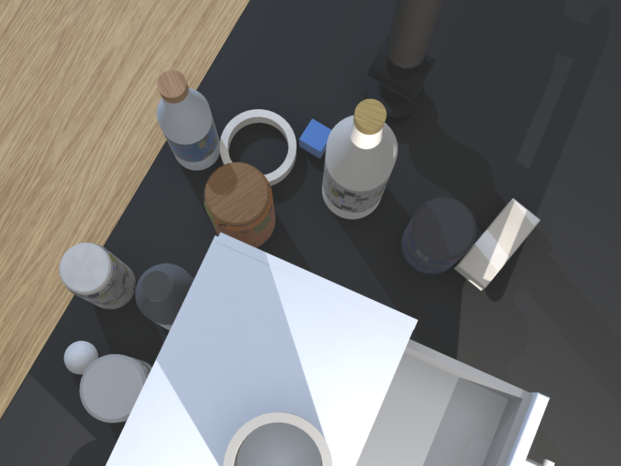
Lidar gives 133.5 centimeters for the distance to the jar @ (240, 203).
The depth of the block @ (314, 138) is 152.4 centimeters.
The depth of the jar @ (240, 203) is 133.5 centimeters.
